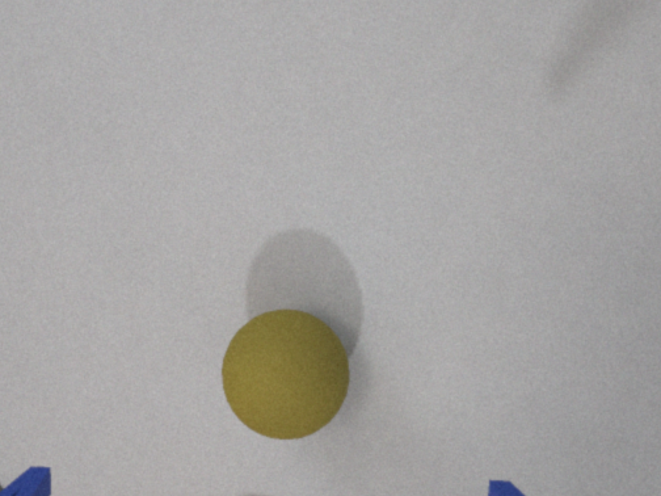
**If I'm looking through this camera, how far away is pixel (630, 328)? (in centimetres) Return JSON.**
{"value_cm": 21.8}

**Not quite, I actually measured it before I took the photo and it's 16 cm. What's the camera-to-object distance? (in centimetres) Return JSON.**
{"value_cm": 16}

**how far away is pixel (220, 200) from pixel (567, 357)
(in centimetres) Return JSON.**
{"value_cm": 9.4}

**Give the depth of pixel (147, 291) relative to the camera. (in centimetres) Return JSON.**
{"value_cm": 19.2}

